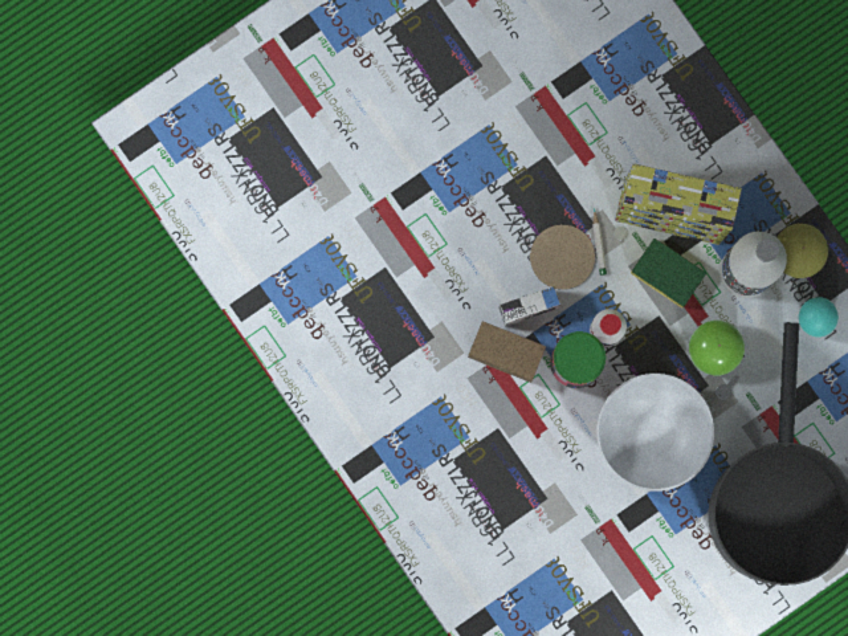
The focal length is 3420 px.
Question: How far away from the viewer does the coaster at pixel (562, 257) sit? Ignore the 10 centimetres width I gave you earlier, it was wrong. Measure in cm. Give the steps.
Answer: Actual span ≈ 9.1 cm
Edges: (530, 257), (594, 257)
Span in the image = 594 − 530 = 64 px
Depth = focal length × actual span / span in the image = 3420 × 9.1 / 64 = 486.3 cm
